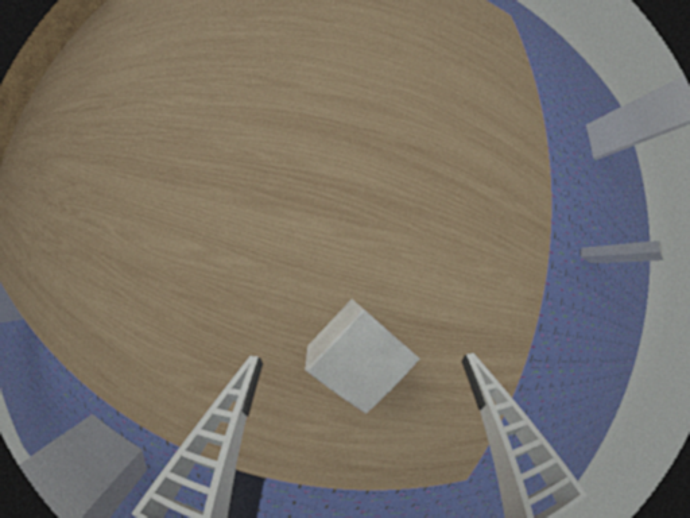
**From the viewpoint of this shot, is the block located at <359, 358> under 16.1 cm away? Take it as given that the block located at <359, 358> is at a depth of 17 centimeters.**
no

